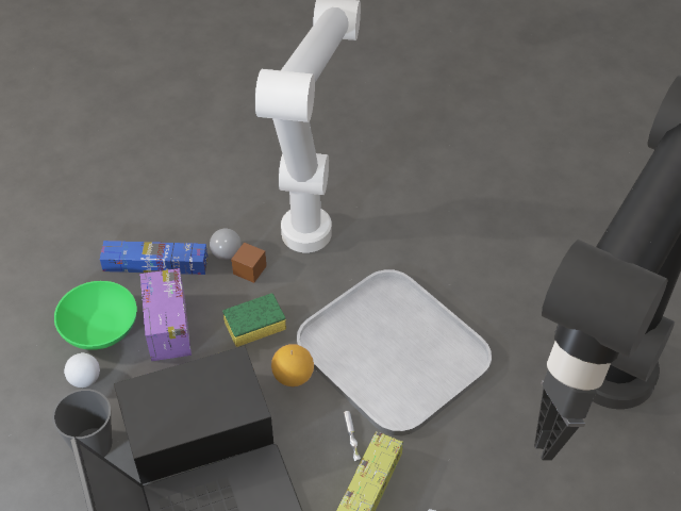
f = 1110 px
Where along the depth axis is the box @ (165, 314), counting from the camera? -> 1.85 m
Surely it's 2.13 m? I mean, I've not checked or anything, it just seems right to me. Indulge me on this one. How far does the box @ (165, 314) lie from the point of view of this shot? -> 1.85 m
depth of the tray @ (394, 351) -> 1.88 m
